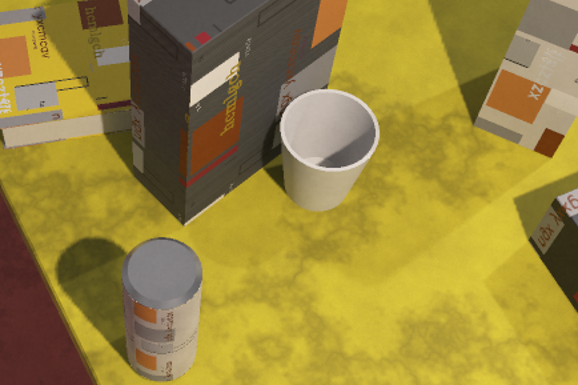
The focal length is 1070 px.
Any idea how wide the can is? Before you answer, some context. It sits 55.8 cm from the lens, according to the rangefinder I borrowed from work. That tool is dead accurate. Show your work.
Depth = 55.8 cm (from the question)
Edges: (124, 309), (199, 309)
Apparent span = 199 - 124 = 75 px
Physical span = depth * apparent span / focal length = 55.8 * 75 / 1070 = 3.9 cm
